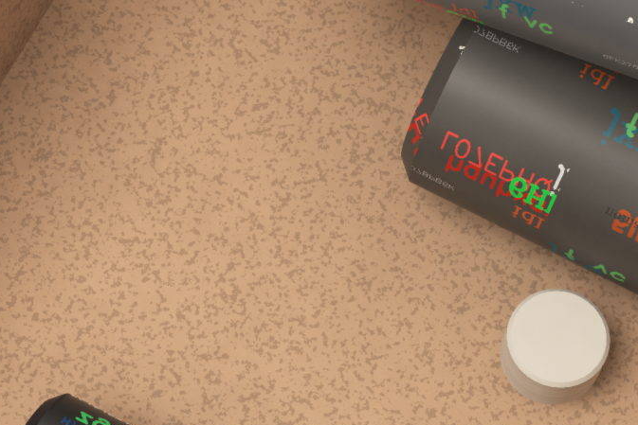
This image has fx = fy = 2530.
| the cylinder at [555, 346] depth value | 32.4 in |
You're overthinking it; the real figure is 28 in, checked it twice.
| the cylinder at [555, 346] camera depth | 28 in |
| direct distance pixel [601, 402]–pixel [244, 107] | 5.4 in |
